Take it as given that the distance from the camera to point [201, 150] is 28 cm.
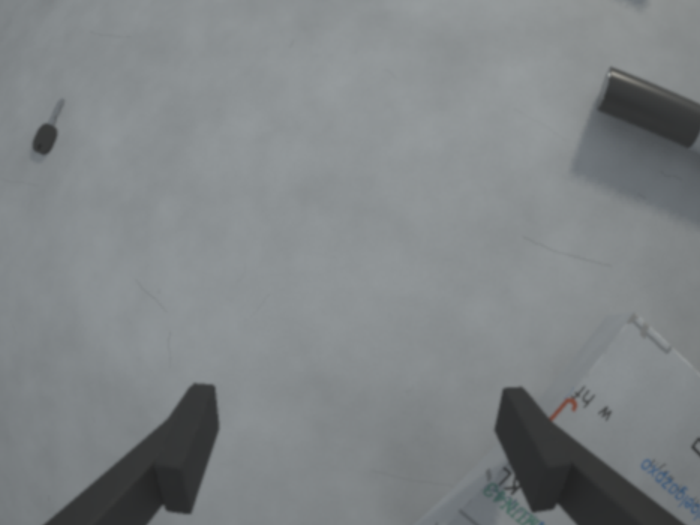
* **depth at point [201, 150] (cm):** 28
